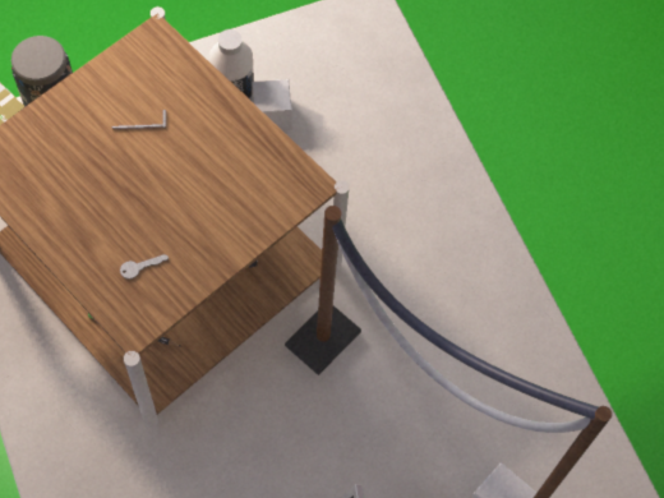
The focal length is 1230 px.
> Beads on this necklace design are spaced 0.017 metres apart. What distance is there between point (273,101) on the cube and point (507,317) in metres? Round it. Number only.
0.4
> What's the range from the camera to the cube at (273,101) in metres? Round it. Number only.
1.6
